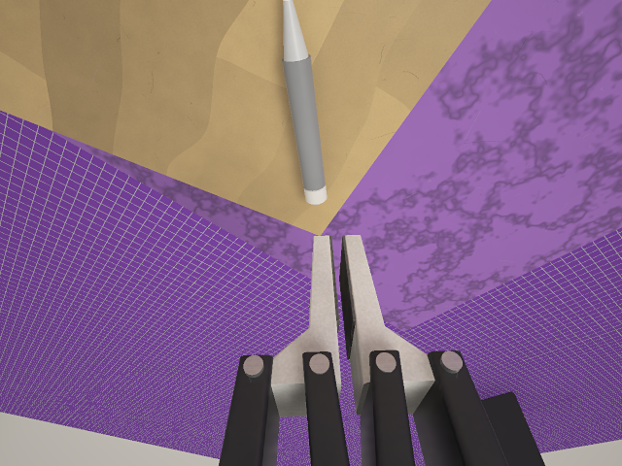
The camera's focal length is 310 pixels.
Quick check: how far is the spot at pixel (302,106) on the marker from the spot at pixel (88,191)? 52.5 in or so.
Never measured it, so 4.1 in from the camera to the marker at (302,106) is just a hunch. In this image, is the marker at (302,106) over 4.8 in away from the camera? yes
